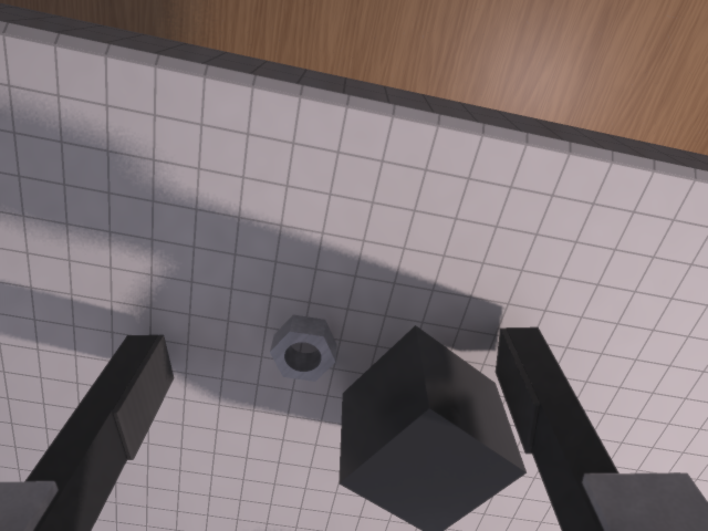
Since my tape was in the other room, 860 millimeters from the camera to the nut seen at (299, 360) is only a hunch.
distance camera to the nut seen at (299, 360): 149 millimeters
